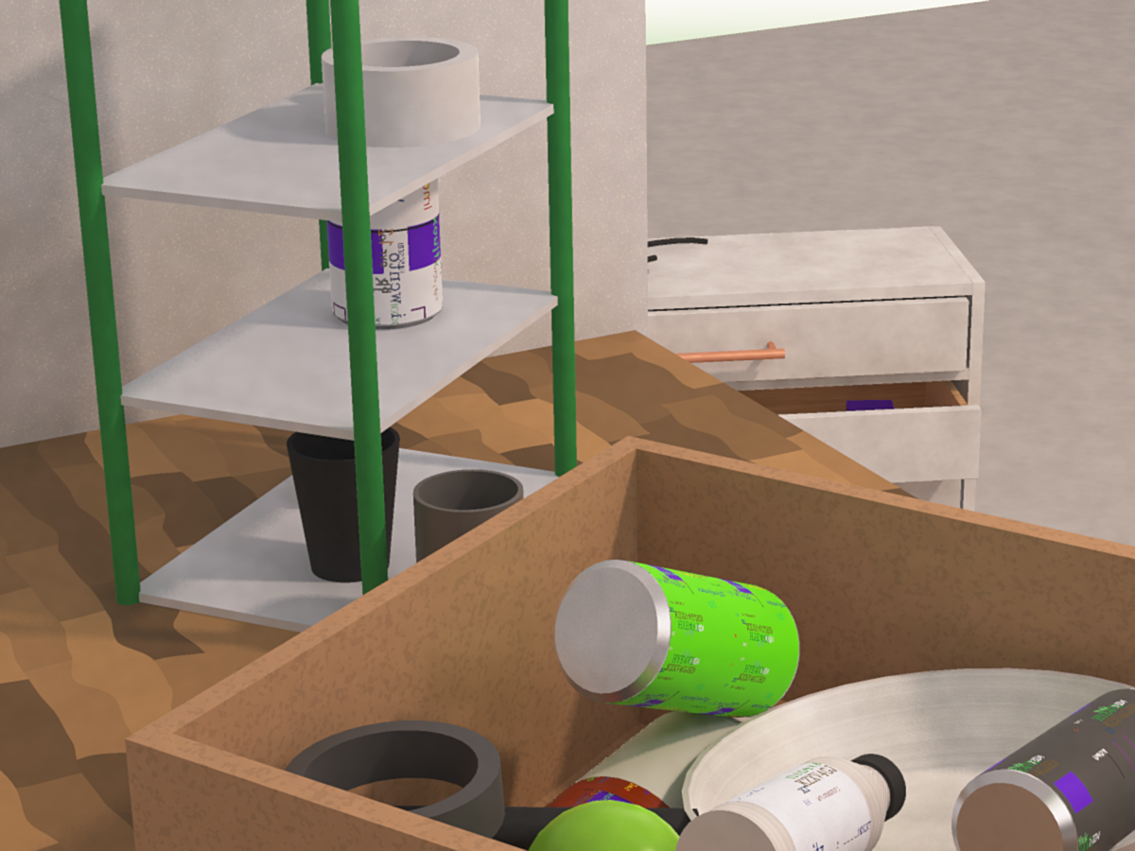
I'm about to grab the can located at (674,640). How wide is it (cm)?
6
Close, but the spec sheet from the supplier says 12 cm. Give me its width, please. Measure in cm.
12
